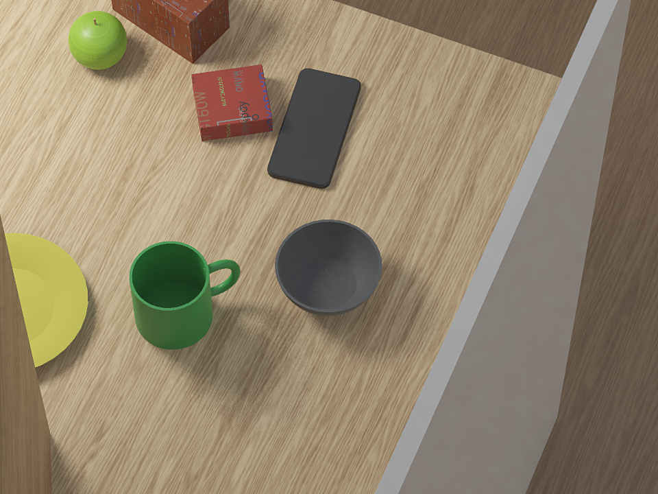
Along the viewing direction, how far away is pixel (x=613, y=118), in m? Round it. About 3.8 metres
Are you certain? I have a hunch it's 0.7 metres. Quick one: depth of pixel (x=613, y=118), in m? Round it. About 3.8 metres
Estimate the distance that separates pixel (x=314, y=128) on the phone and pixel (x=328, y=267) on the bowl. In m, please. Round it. About 0.2 metres
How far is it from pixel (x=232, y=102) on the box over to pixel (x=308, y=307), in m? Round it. About 0.3 metres
